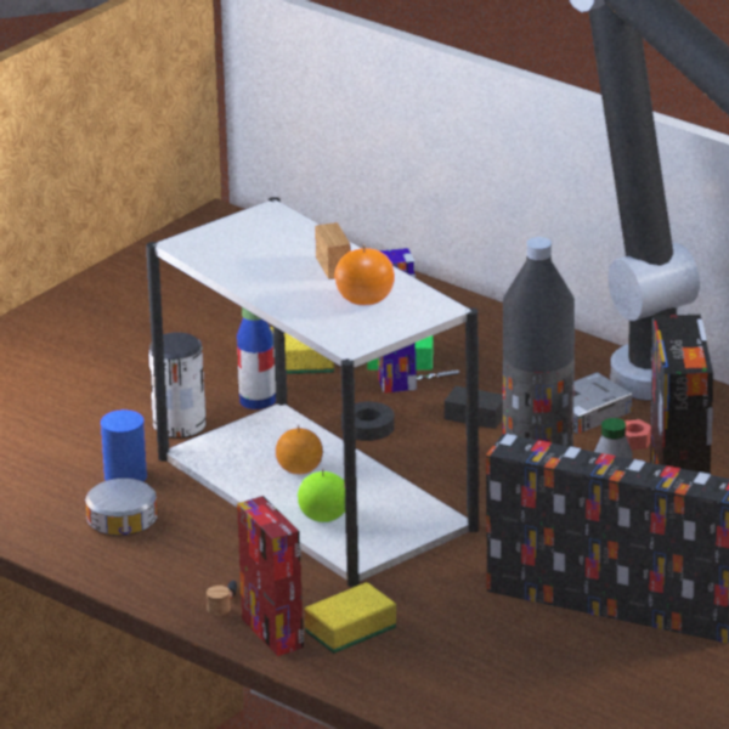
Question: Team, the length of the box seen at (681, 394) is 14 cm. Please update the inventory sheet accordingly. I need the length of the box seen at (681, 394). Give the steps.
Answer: Actual size ≈ 14.0 cm (given)
So the length is 14.0 cm.
